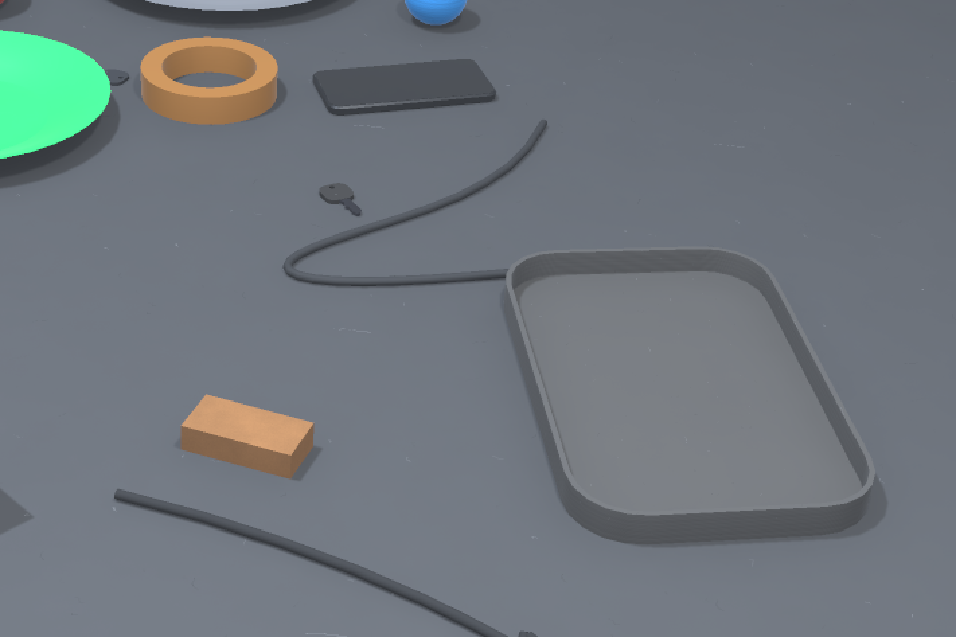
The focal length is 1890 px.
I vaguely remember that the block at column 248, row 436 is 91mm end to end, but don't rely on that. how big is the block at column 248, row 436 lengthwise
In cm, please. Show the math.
Distance ≈ 112.5 cm
Opposite edges: (185, 419), (307, 452)
Size in pixels = √((307 − 185)² + (452 − 419)²) = 126 px
Actual size = distance × size in pixels / focal length = 112.5 × 126 / 1890 = 7.5 cm
